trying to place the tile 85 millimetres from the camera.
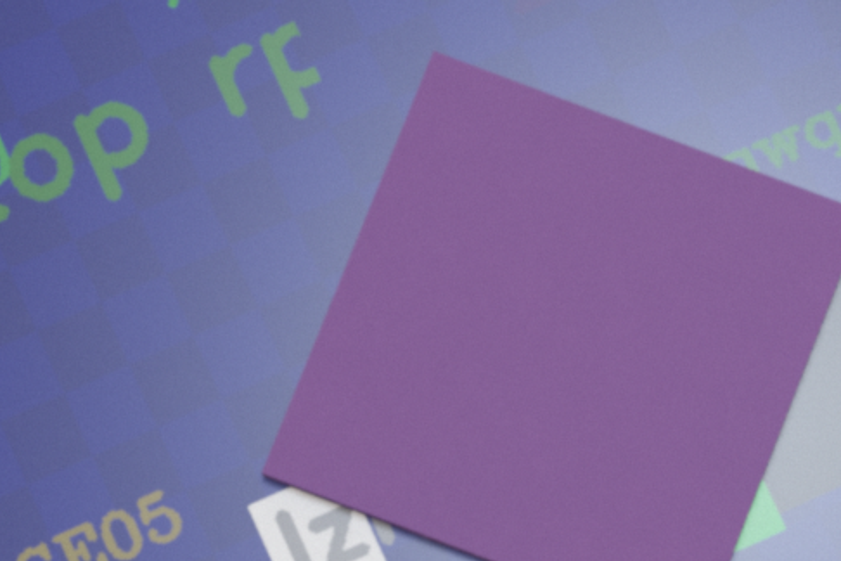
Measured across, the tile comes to 64 millimetres.
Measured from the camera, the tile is 534 millimetres away.
